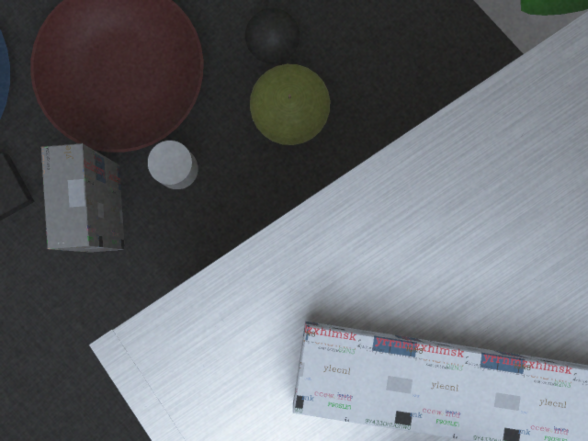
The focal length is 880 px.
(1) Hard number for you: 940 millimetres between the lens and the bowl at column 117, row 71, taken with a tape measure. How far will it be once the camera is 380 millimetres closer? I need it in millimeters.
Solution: 560 millimetres.
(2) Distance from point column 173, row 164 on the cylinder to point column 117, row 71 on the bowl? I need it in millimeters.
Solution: About 137 millimetres.
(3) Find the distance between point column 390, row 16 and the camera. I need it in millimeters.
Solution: About 947 millimetres.
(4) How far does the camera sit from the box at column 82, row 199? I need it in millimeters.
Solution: About 773 millimetres.
